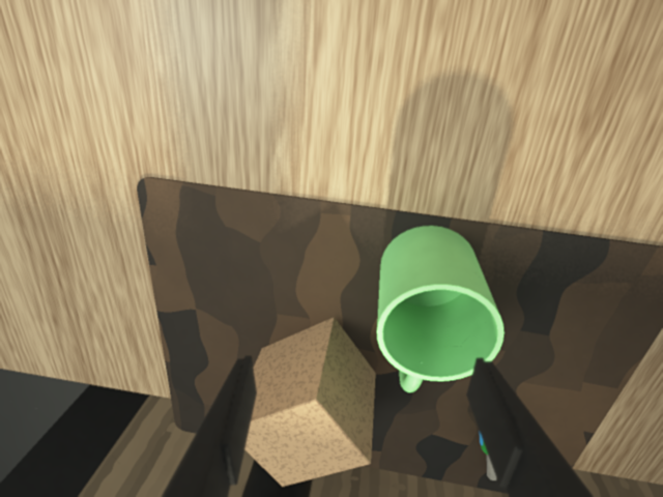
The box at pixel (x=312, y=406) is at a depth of 24 centimetres.
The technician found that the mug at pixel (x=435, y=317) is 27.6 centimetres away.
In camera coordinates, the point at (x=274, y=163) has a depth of 26.1 centimetres.
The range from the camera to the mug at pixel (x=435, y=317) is 27.6 centimetres.
